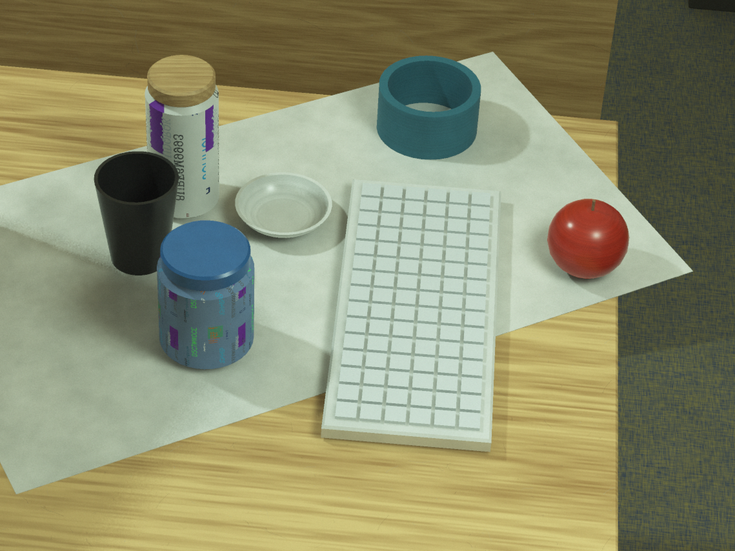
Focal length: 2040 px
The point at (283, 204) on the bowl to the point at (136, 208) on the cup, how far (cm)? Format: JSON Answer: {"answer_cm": 17}
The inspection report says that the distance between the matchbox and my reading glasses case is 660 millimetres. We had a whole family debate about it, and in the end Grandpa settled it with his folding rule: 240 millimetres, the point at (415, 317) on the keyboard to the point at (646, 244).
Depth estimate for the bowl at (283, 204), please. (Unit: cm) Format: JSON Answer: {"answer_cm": 182}
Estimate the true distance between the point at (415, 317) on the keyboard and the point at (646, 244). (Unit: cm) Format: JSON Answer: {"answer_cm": 24}
